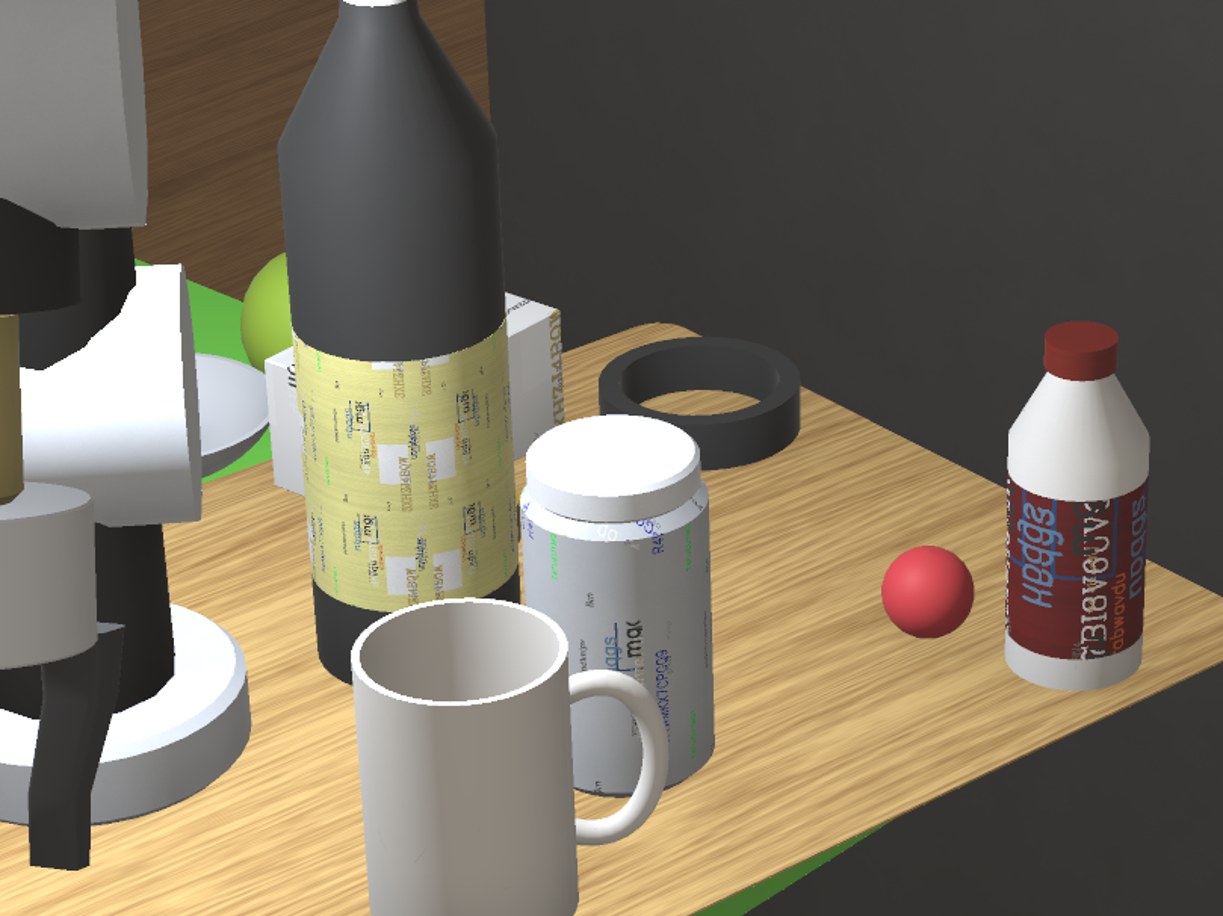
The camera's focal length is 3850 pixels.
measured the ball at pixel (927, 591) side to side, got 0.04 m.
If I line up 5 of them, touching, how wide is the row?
0.2 m

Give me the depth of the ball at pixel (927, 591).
About 1.67 m

